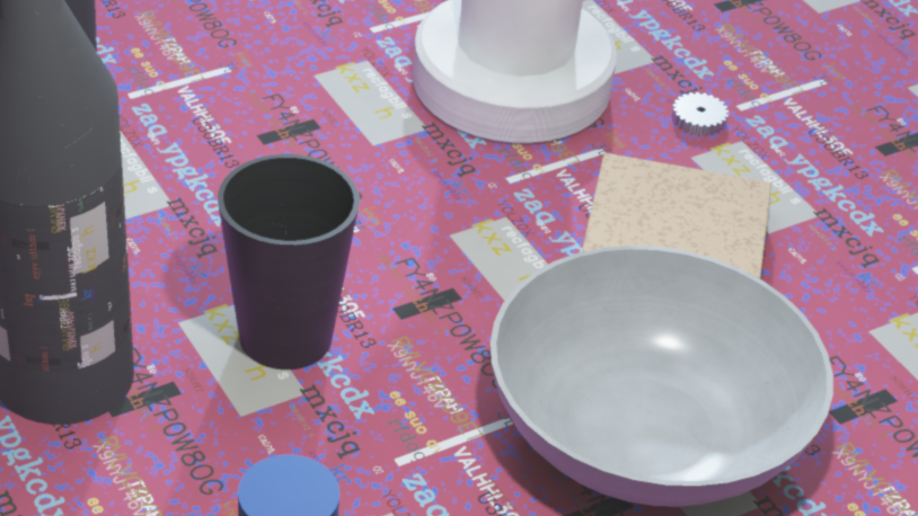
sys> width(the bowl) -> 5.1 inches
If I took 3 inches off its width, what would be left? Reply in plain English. That would be 2.1 inches.
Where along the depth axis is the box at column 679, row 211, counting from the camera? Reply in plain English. It's 31.9 inches away.
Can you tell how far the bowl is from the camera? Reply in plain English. 29.9 inches from the camera.
